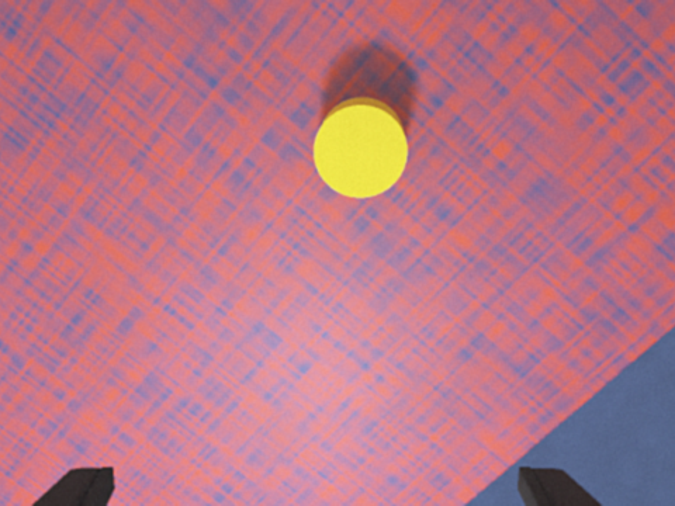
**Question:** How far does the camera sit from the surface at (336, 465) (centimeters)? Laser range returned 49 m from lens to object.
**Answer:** About 49 cm, going by the photo. Is 49 m a typo?

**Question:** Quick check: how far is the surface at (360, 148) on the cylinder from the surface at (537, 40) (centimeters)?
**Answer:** about 11.3 cm

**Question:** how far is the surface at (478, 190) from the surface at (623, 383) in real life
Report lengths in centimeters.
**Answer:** about 83.9 cm

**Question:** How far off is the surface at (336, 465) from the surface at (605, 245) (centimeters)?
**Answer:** about 22.2 cm

